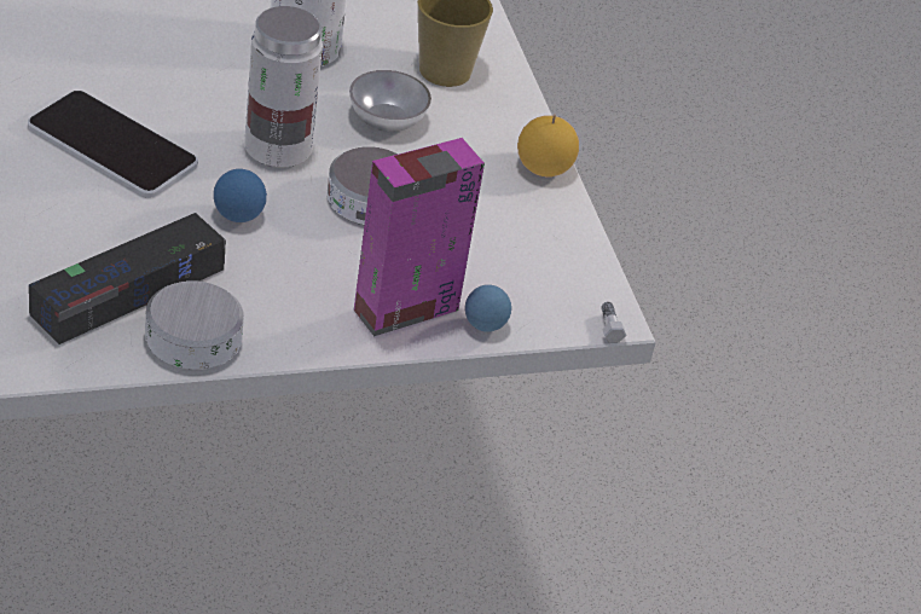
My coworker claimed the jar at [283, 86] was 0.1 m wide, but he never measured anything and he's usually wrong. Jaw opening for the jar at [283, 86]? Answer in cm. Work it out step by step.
Distance ≈ 191.1 cm
Edge pixels: (250, 83), (317, 90)
Size in pixels = sqrt((317 - 250)^2 + (90 - 83)^2) = 67 px
Focal length ≈ 2030 px
Physical size = distance * size in pixels / focal length = 191.1 * 67 / 2030 = 6.3 cm
